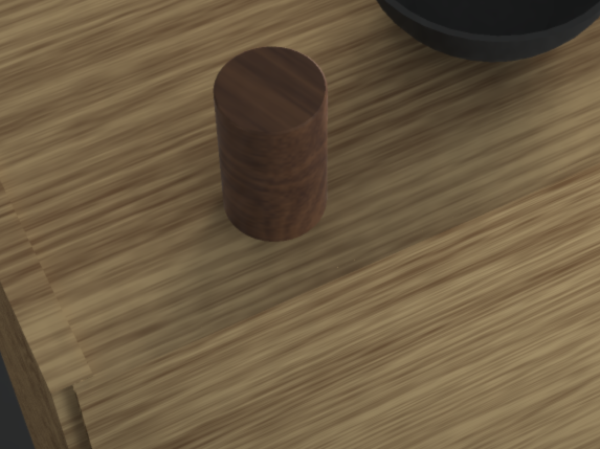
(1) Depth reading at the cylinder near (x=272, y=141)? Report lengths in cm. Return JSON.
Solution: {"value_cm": 49}
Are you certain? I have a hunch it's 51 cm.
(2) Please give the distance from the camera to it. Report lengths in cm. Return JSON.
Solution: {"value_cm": 49}
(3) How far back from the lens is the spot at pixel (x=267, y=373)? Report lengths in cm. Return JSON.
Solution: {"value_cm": 56}
